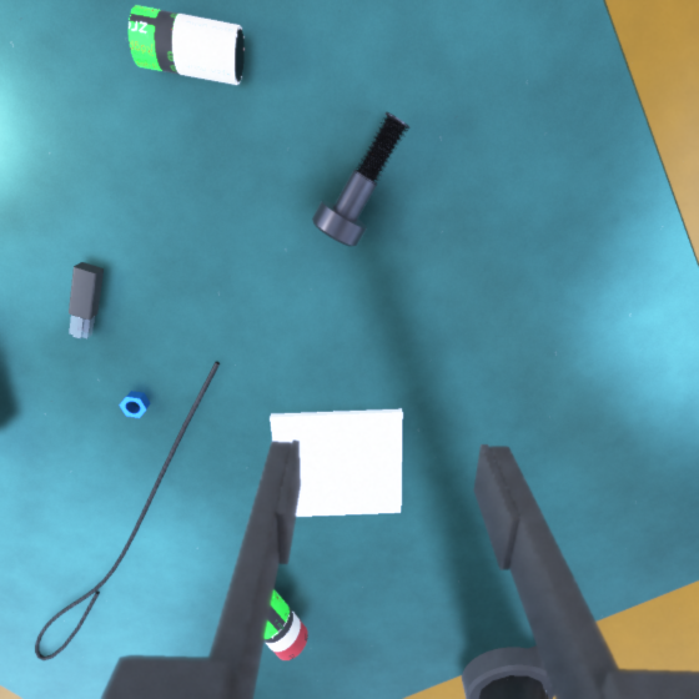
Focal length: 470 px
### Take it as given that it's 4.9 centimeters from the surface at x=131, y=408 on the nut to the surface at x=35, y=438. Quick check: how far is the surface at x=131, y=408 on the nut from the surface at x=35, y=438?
From what you told me, 4.9 centimeters.

